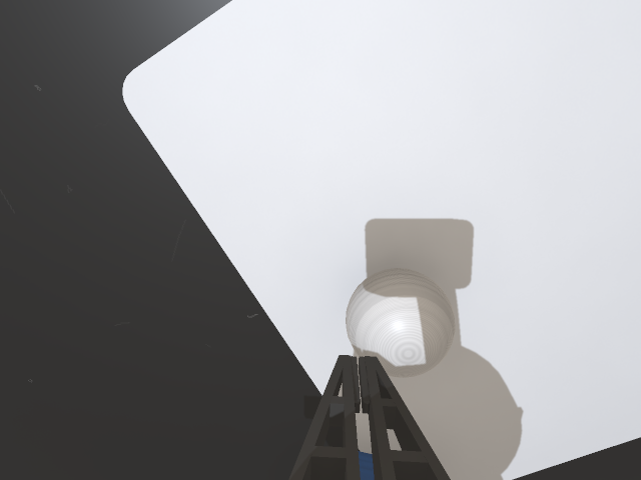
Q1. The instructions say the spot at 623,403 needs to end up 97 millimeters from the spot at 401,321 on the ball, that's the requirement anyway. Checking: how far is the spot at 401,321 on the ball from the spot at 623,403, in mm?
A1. ~134 millimeters.

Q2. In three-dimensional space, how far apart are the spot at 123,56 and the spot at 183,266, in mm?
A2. ~82 millimeters.

